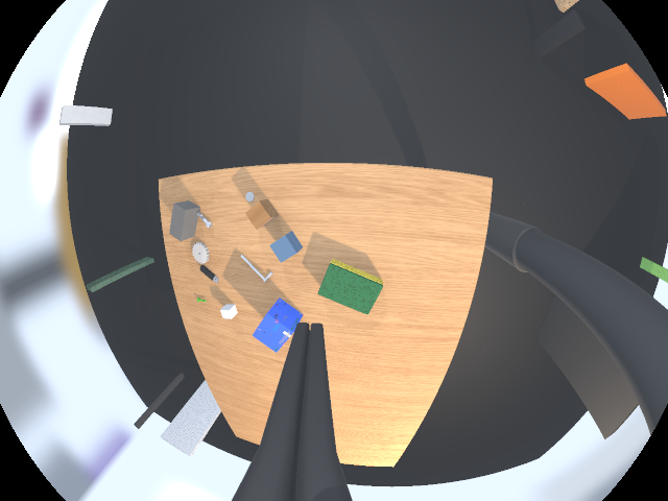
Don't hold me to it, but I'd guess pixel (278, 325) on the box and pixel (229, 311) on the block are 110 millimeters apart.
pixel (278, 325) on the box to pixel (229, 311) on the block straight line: 142 millimeters.
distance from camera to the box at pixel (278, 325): 394 millimeters.
